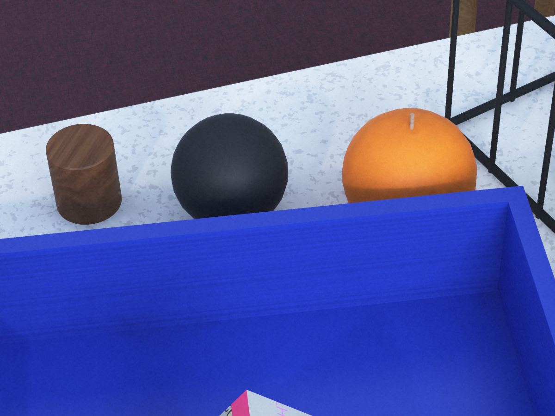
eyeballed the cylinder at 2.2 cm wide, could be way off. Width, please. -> 3.9 cm
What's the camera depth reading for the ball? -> 79.9 cm
